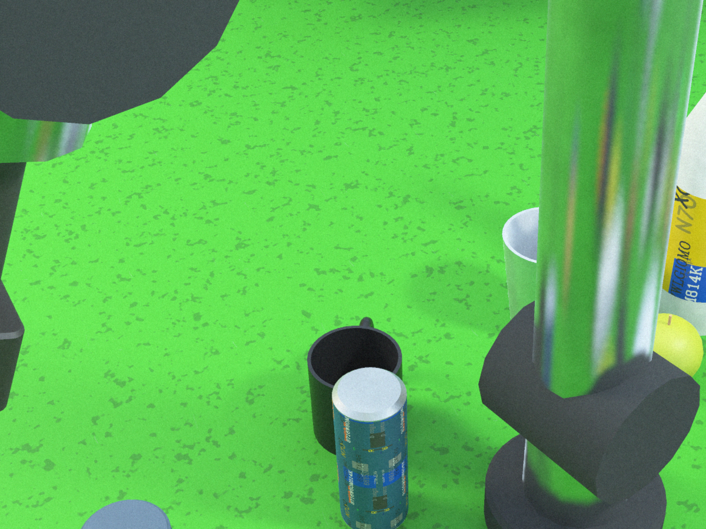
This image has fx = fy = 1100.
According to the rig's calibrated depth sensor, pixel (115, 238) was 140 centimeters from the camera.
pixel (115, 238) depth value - 140 centimeters
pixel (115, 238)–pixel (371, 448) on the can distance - 59.1 centimeters
